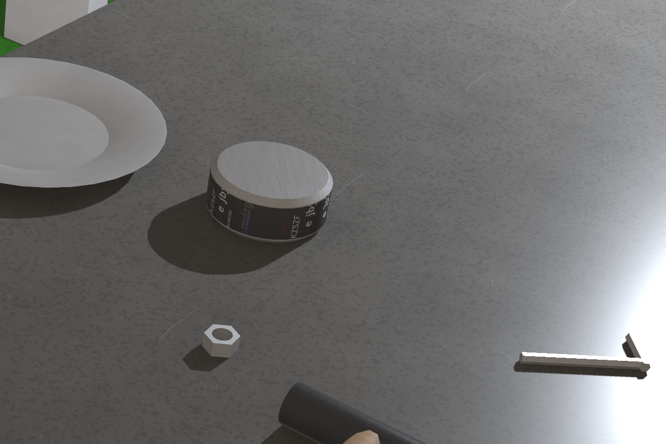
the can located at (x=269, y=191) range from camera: 1.06 m.
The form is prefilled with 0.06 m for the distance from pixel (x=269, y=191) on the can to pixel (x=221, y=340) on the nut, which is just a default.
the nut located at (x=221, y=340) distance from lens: 0.95 m.
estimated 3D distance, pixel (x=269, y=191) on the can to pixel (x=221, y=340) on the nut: 0.14 m.
